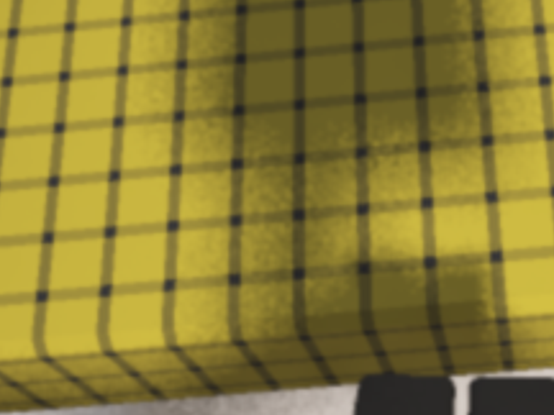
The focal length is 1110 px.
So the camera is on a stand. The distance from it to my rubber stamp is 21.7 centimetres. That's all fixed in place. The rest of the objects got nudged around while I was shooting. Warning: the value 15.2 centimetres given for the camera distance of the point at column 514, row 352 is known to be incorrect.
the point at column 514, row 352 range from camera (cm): 16.8
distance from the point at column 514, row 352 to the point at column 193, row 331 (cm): 4.9
